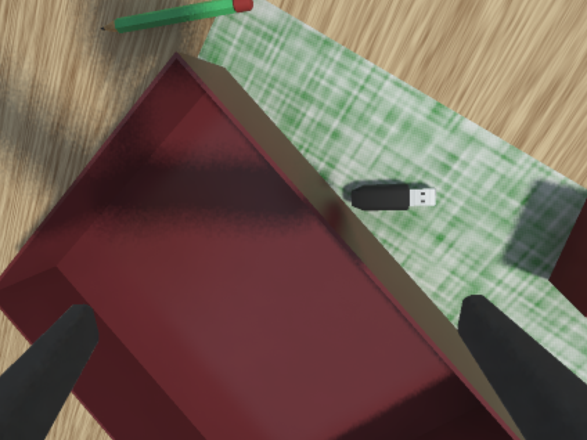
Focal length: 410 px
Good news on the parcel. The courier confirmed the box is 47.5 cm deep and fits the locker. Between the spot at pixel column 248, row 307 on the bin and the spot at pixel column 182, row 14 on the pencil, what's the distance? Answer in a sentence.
It comes to 16.6 cm.
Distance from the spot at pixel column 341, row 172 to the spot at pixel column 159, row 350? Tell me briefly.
approx 16.8 cm
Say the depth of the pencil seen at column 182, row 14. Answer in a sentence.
The camera is 21.1 cm from the pencil seen at column 182, row 14.
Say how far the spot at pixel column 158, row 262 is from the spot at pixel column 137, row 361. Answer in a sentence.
It's about 7.7 cm.
